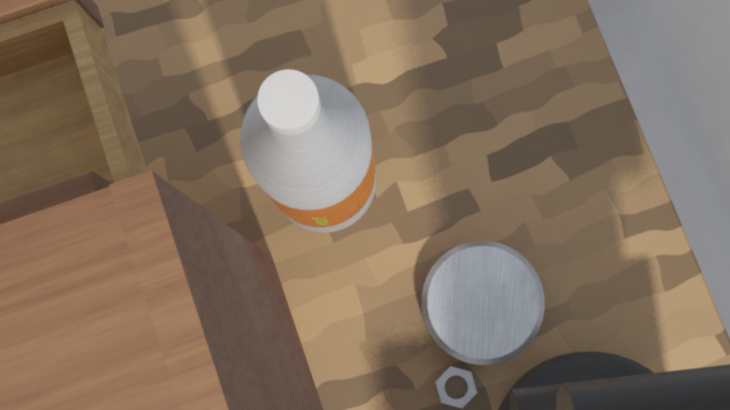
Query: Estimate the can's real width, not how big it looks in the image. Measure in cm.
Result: approx. 8.4 centimetres
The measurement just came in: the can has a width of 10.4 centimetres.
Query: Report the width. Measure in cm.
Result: 10.4 centimetres
